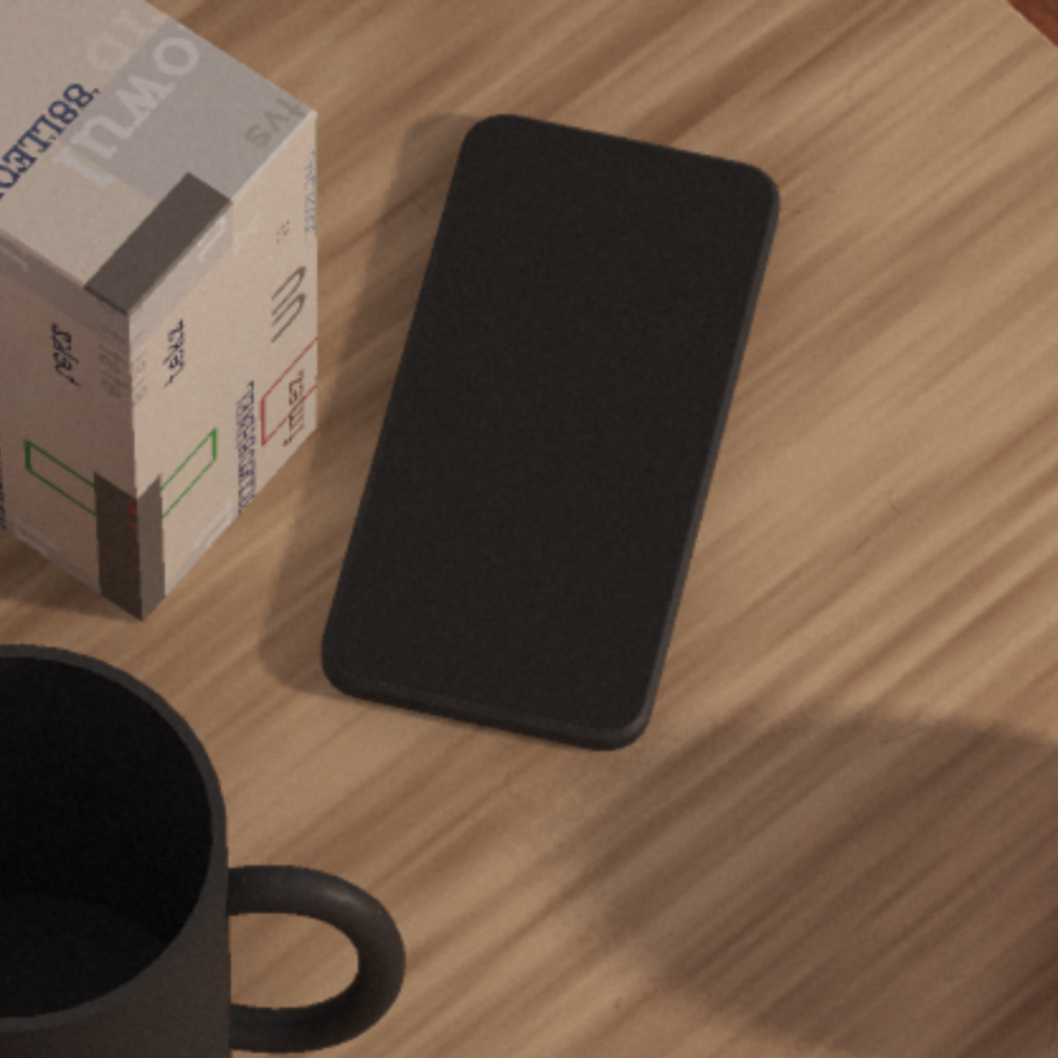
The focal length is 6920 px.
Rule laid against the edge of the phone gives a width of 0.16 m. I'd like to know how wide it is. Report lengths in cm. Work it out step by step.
Real size = 16.0 cm (your figure)
So the width is 16.0 cm.
